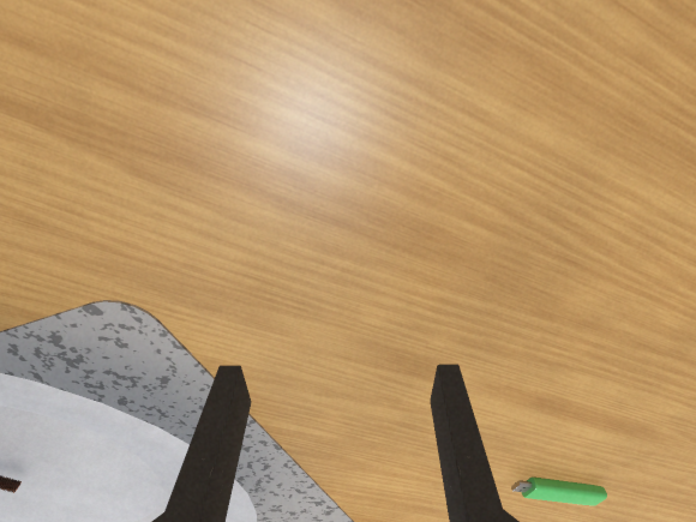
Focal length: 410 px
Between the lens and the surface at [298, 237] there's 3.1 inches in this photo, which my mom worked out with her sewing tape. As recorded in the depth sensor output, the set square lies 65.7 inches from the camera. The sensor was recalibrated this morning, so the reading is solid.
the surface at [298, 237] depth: 3.1 inches
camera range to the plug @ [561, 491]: 5.5 inches
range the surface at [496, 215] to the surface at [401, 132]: 1 inch
